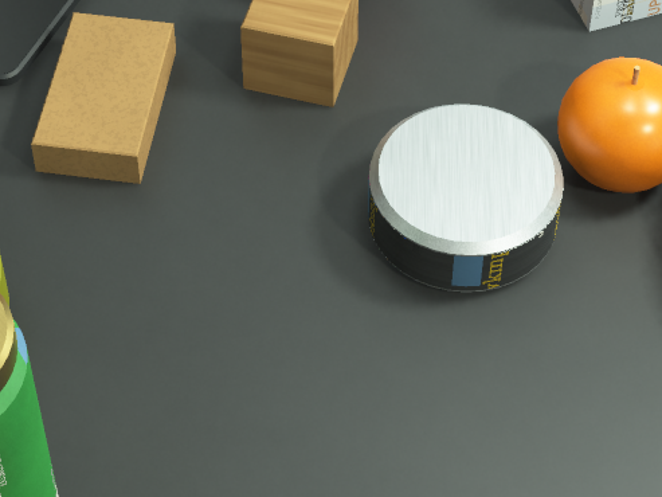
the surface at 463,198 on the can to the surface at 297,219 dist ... 8 cm
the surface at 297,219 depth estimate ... 87 cm
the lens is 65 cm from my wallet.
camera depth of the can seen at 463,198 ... 83 cm
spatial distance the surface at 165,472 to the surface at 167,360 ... 5 cm
